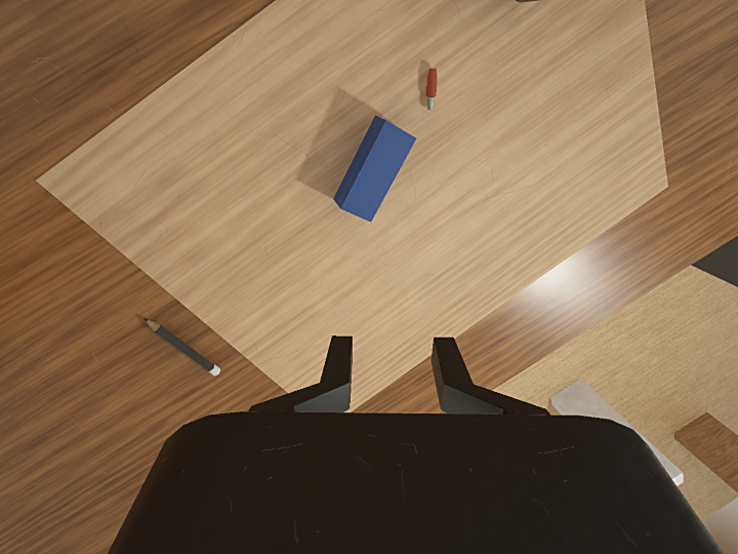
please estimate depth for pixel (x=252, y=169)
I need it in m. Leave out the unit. 0.35
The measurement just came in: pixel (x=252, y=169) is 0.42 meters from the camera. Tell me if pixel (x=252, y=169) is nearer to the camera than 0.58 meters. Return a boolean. True
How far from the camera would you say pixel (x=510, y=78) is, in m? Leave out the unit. 0.46
